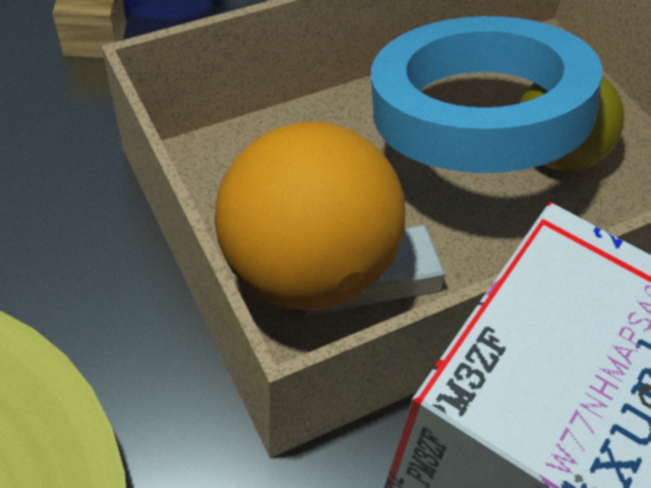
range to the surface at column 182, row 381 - 38.6 centimeters.
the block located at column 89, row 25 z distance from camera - 48.9 centimeters.
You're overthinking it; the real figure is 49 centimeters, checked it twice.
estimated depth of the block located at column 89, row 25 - 49 centimeters.
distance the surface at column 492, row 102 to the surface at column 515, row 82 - 2.4 centimeters.
